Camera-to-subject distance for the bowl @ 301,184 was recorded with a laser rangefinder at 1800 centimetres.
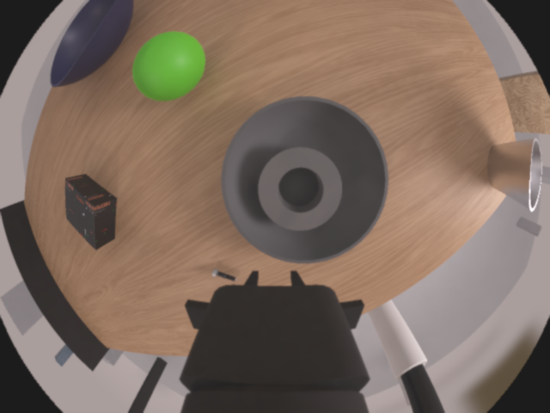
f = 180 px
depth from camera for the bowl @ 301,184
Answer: It looks closer to 14.5 centimetres, so I'd double-check that 1800 centimetres.
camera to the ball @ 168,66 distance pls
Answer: about 8.1 centimetres
